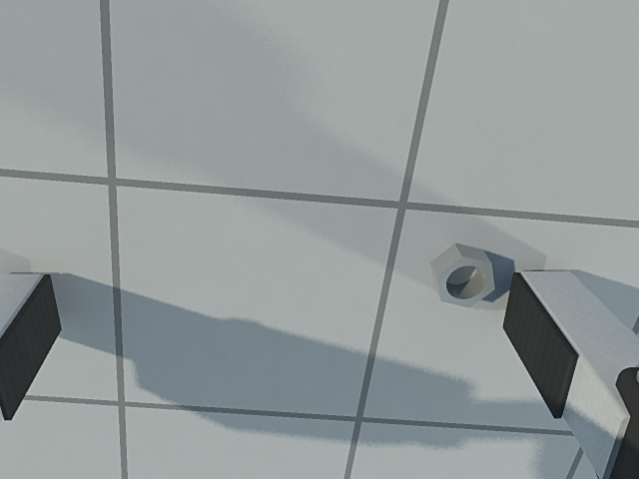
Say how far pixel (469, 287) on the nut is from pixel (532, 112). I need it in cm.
~3.3 cm
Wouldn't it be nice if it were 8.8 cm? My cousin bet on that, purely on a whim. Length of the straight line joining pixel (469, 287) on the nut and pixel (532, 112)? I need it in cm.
Approximately 3.3 cm.
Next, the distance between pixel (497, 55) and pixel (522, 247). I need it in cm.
Approximately 3.5 cm.
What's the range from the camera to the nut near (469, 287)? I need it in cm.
Depth: 11.2 cm.
